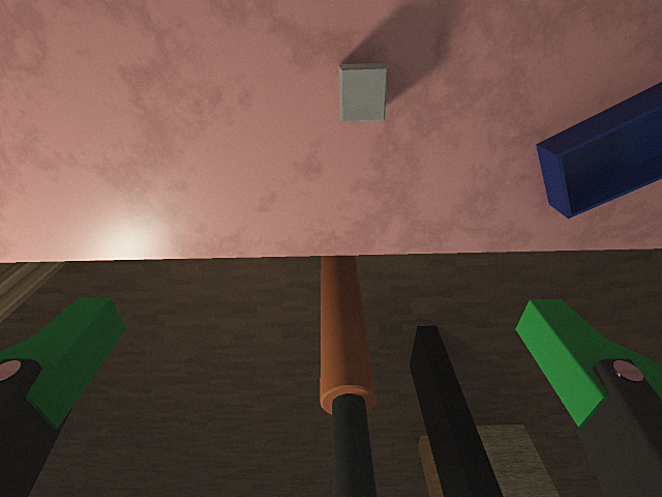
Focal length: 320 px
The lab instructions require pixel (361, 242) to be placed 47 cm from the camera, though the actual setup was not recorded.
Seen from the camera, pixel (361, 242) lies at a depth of 36.4 cm.
